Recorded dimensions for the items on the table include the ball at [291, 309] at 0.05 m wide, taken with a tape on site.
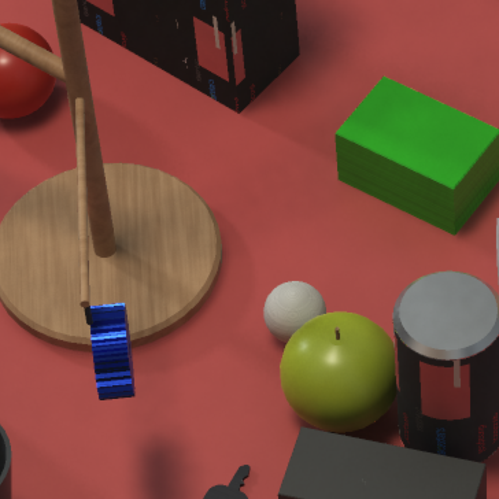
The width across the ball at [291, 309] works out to 0.05 m.
